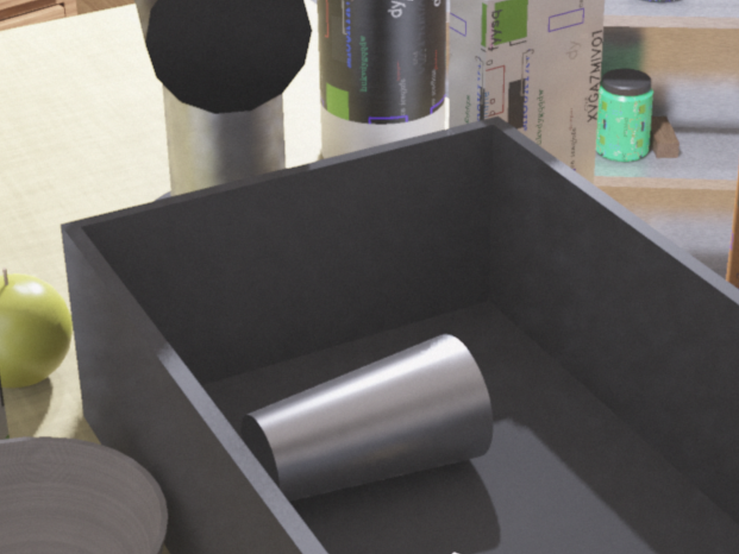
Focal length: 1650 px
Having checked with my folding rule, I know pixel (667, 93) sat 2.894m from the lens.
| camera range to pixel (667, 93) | 2.894m |
